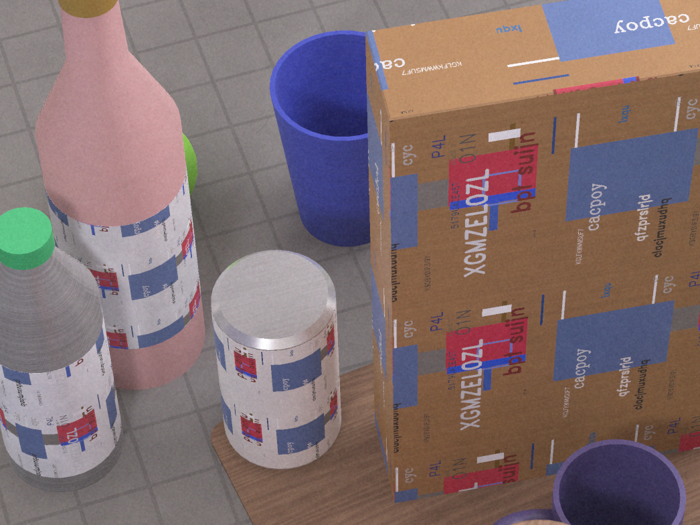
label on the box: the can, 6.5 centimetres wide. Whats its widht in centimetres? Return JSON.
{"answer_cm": 6.5}

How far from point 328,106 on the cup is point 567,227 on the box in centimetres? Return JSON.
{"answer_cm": 30.7}

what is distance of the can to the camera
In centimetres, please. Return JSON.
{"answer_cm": 127.7}

